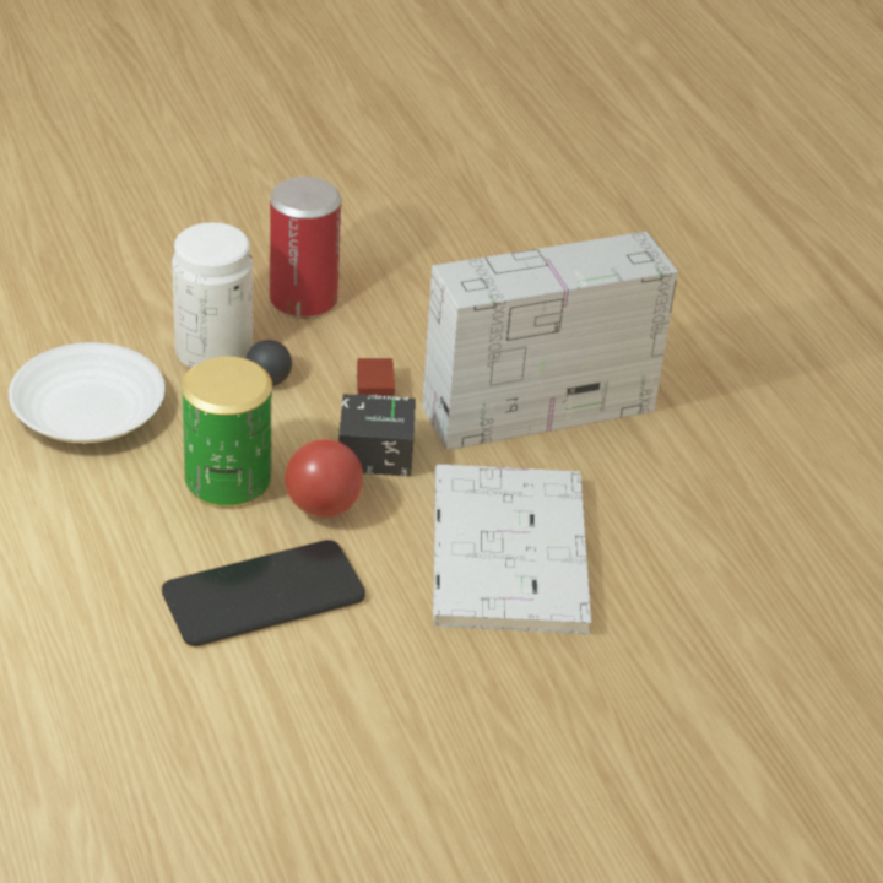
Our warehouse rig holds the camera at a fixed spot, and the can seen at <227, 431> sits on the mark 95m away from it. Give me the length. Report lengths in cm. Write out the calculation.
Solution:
95m can't be right, so I'll go by the picture.
Distance ≈ 163.9 cm
Edges: (226, 357), (226, 505)
Apparent span = 505 - 357 = 148 px
Focal length ≈ 1960 px
Actual span = distance × apparent span / focal length = 163.9 × 148 / 1960 = 12.4 cm
